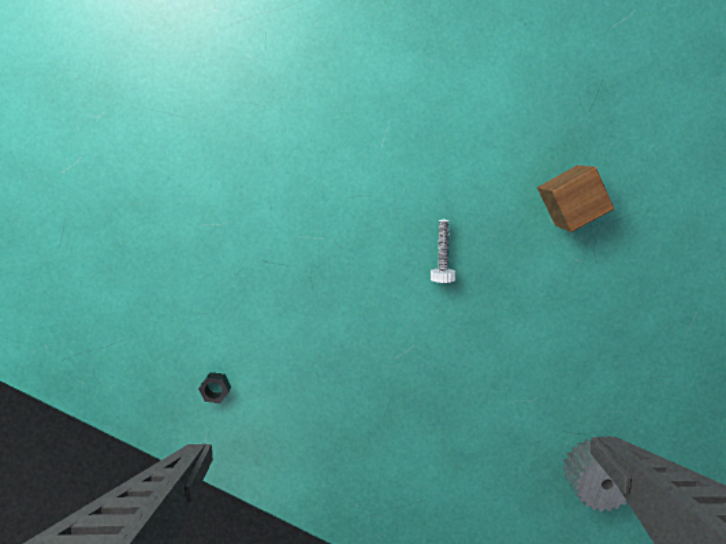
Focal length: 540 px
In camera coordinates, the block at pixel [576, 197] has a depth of 28.9cm.
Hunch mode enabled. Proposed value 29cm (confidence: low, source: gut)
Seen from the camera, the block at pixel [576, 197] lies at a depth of 28.9cm.
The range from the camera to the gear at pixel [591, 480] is 33.4cm.
